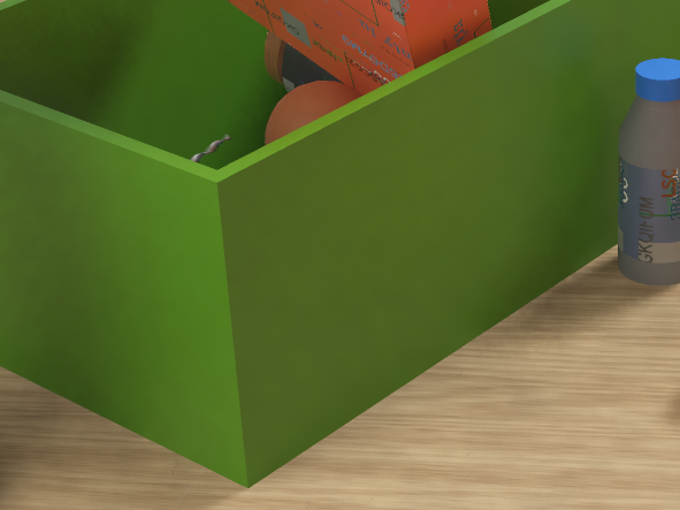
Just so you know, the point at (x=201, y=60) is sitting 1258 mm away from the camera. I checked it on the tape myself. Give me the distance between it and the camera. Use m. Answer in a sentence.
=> It's 1.258 metres, as stated.
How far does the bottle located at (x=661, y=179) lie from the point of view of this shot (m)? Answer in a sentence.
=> That's 1.124 metres.
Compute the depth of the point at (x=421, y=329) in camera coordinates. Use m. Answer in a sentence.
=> That's 1.078 metres.
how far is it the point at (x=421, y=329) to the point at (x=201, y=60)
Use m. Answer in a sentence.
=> I get 0.273 metres.
